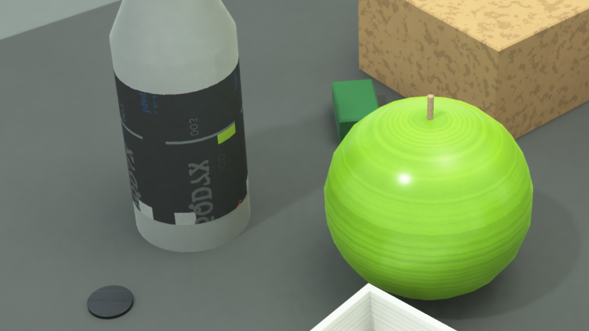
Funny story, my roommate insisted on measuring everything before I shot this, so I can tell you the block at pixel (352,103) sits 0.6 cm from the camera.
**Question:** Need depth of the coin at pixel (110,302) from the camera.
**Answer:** Looks like 0.51 m.

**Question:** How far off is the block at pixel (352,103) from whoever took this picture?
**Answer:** About 0.599 m, going by the photo. Is 0.6 cm a typo?

